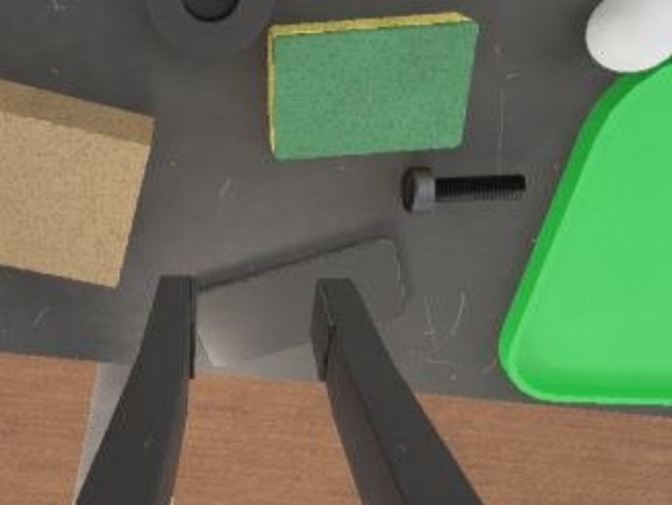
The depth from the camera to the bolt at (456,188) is 40.7 centimeters.
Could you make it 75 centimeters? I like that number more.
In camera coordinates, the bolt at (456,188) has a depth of 40.7 centimeters.
